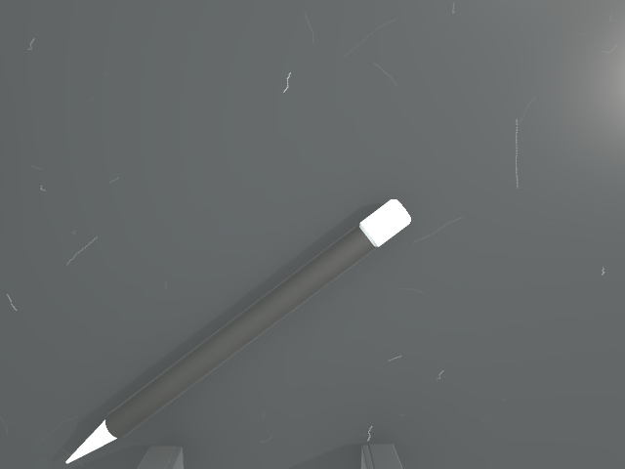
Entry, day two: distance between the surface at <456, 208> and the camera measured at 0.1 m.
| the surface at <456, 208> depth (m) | 0.1 |
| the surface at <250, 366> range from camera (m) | 0.11 |
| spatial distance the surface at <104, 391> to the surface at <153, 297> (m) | 0.03 |
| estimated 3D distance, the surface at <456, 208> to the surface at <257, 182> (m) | 0.05 |
